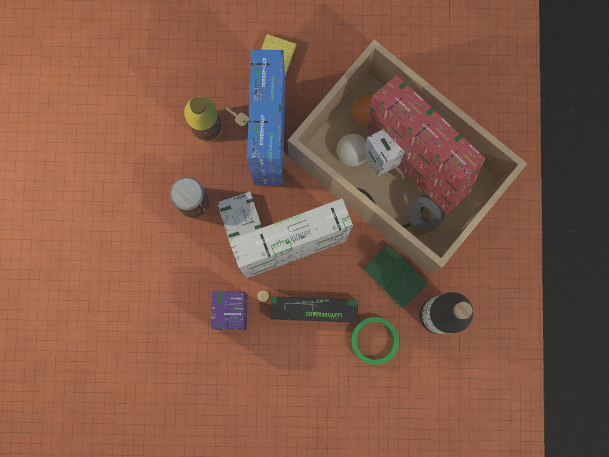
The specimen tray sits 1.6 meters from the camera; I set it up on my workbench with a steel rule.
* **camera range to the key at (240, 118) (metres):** 2.01
